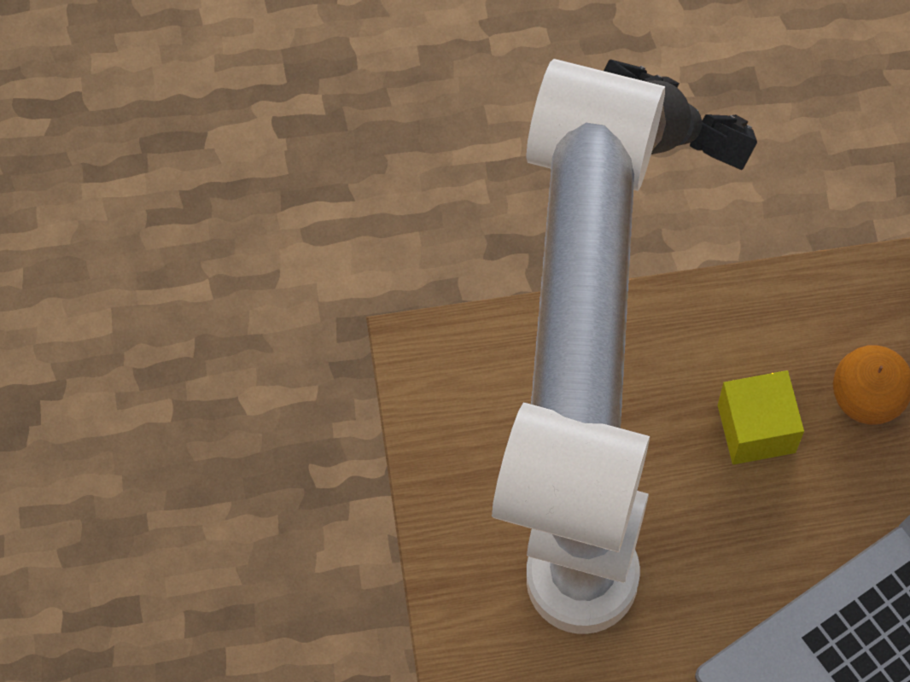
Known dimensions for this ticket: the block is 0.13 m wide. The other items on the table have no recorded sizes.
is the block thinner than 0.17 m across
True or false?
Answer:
true
